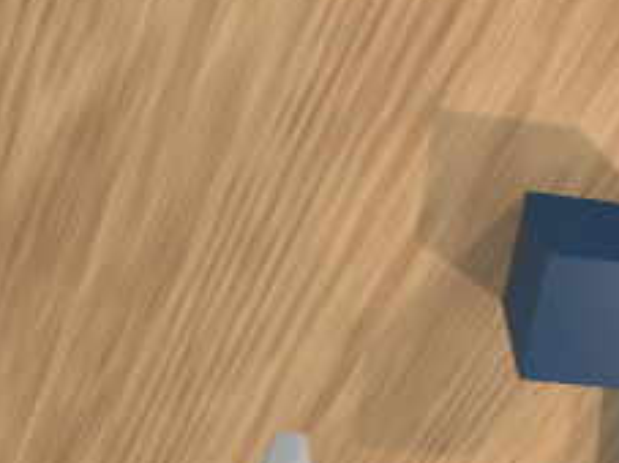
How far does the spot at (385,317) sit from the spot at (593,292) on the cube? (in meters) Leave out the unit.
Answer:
0.081
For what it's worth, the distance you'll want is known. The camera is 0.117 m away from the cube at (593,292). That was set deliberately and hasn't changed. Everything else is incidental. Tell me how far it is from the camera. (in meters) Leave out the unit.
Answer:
0.117
